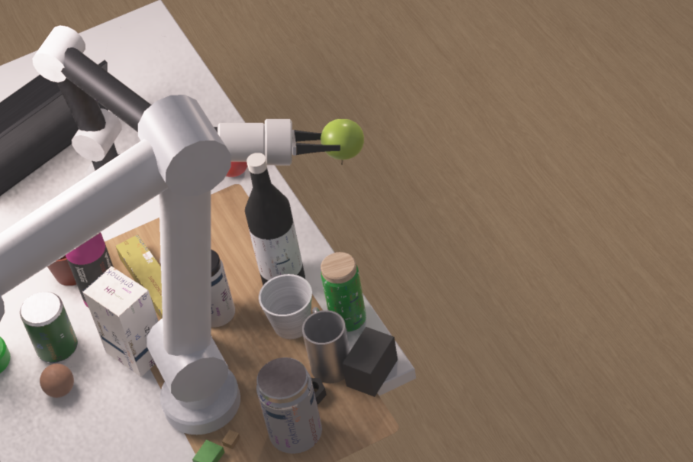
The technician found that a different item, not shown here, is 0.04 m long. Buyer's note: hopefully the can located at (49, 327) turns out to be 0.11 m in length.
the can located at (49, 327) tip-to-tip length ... 0.12 m
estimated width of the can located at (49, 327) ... 0.07 m
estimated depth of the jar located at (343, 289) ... 2.53 m
